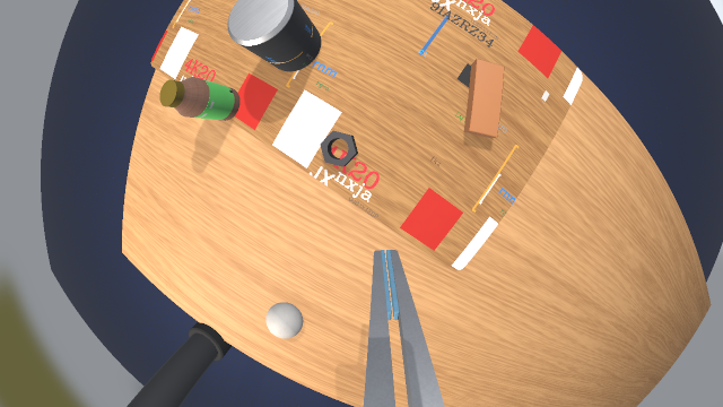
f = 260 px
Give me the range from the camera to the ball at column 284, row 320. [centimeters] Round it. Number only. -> 33
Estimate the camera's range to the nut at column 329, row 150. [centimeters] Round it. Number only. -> 30
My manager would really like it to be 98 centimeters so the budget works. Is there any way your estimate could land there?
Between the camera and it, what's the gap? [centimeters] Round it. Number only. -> 30
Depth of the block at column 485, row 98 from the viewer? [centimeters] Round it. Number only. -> 26
